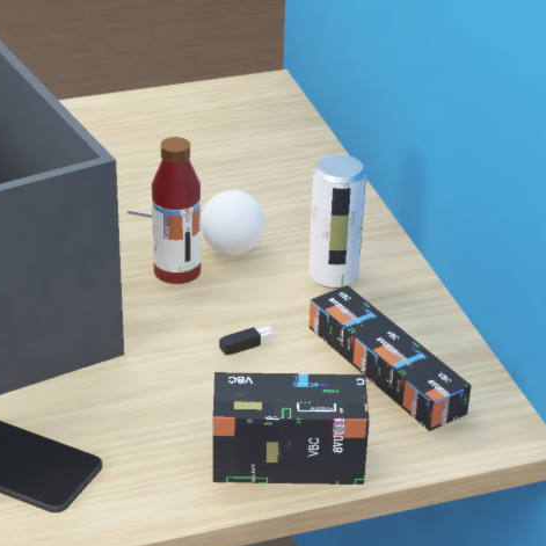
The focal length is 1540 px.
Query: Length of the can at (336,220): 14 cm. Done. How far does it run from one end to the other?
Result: 14 cm
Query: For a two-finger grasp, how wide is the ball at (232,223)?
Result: 7 cm
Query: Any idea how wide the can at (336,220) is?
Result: 5 cm
